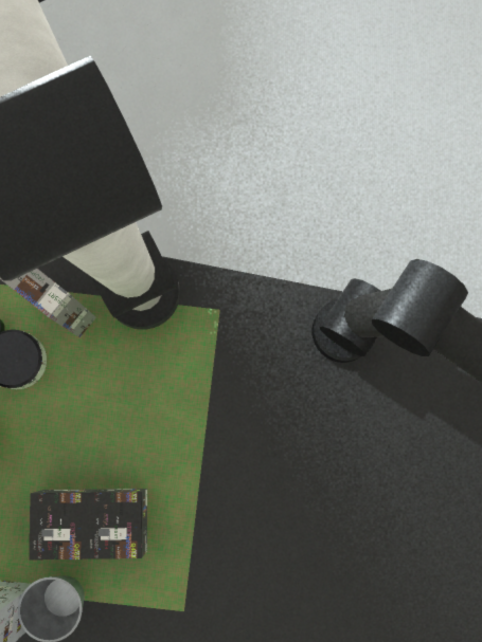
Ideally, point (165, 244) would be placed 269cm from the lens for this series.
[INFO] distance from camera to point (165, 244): 193cm
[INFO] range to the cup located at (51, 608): 101cm
